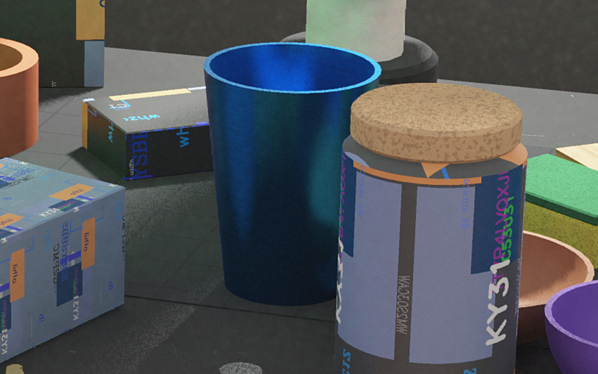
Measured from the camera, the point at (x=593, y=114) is 1.81 meters away.
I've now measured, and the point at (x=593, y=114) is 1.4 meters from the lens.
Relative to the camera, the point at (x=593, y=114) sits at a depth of 1.4 meters.
